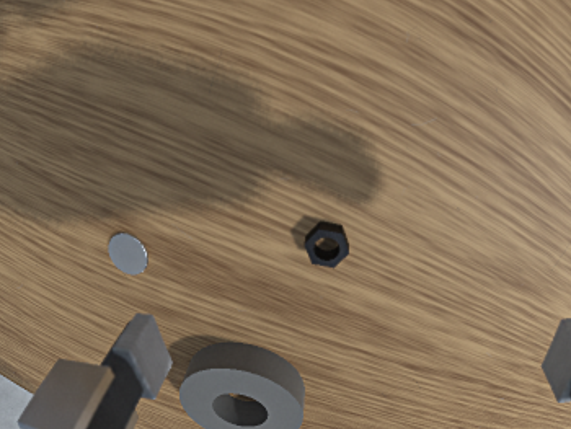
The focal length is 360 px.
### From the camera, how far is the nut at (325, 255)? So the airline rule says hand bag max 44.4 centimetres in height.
14.9 centimetres

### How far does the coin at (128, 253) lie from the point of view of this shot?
16.5 centimetres

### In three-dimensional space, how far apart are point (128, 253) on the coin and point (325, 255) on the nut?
9.5 centimetres

